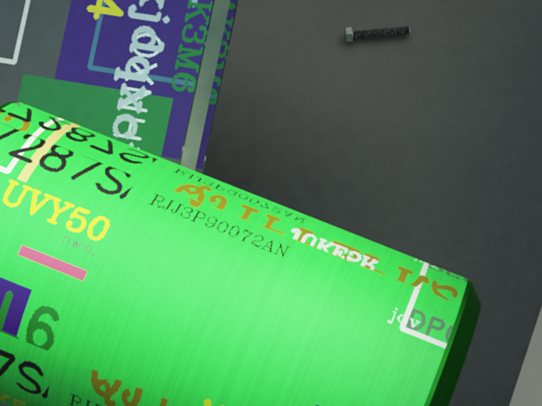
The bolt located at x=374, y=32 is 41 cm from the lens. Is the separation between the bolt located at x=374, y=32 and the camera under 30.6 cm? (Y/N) N
